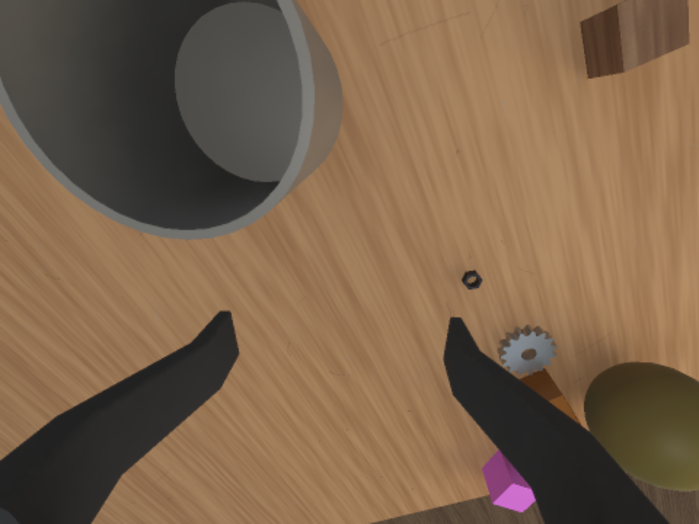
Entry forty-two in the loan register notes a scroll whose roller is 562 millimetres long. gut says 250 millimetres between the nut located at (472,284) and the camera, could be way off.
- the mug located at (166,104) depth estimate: 147 millimetres
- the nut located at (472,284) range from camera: 184 millimetres
